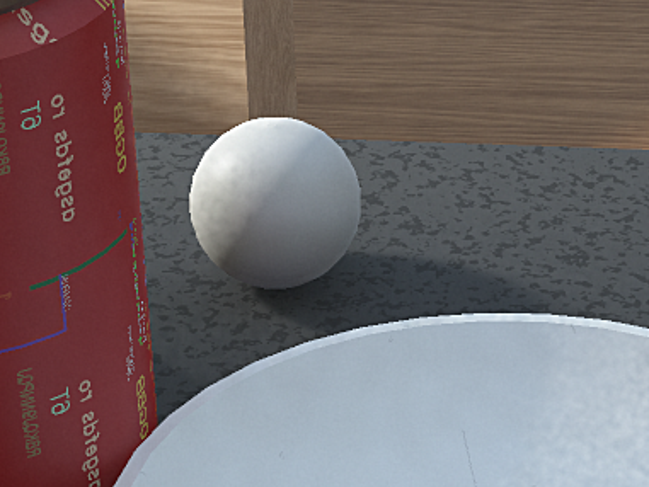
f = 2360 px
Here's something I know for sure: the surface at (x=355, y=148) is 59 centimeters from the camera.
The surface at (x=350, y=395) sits 45 centimeters from the camera.
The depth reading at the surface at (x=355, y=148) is 59 centimeters.
